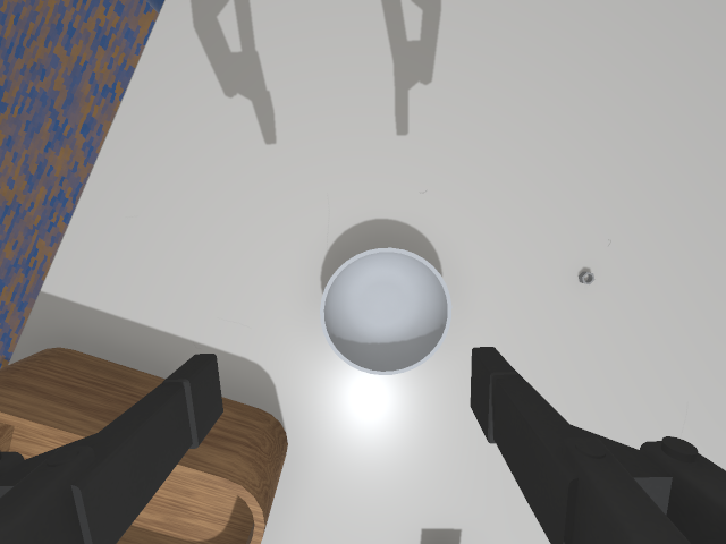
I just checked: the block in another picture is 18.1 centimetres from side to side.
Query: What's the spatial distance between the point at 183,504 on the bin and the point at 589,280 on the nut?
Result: Around 40.2 centimetres.
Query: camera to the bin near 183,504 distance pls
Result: Around 29.9 centimetres.
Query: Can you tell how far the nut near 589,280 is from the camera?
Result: Somewhere near 27.4 centimetres.
